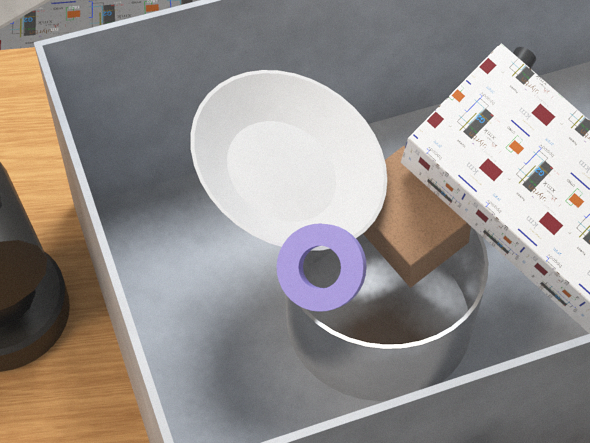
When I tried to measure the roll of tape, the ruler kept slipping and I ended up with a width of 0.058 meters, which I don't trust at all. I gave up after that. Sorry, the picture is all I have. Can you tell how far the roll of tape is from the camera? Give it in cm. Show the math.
Real size ≈ 6.7 cm
Endpoints: (276, 267), (366, 267)
Size in the image = 366 − 276 = 90 px
Focal length ≈ 1220 px
Depth = focal length × real size ÷ size in the image = 1220 × 6.7 ÷ 90 = 90.8 cm
